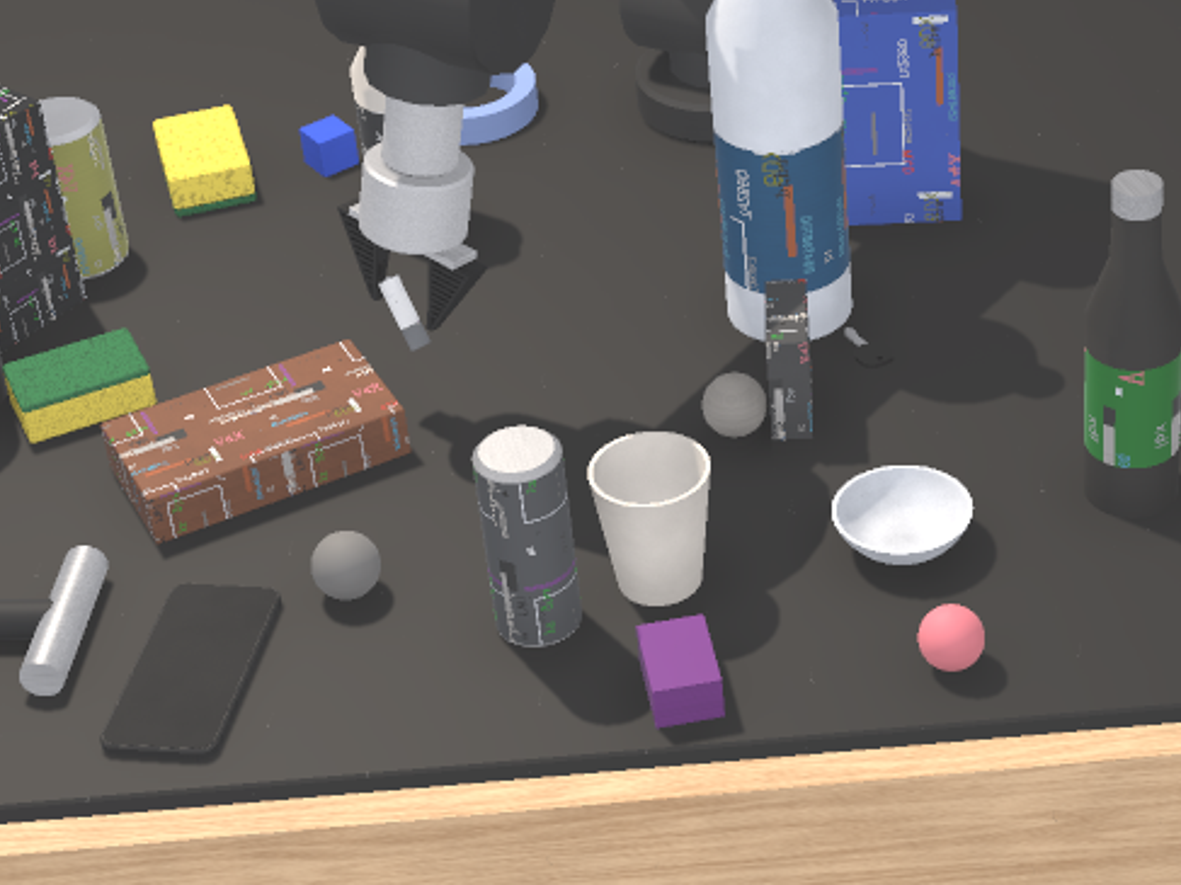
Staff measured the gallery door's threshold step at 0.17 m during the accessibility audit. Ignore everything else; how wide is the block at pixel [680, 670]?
The block at pixel [680, 670] has a width of 0.04 m.
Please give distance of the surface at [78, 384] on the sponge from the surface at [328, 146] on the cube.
The vector from the surface at [78, 384] on the sponge to the surface at [328, 146] on the cube has a length of 0.33 m.
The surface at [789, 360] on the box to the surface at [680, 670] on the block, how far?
In the real scene, the surface at [789, 360] on the box and the surface at [680, 670] on the block are separated by 0.27 m, point to point.
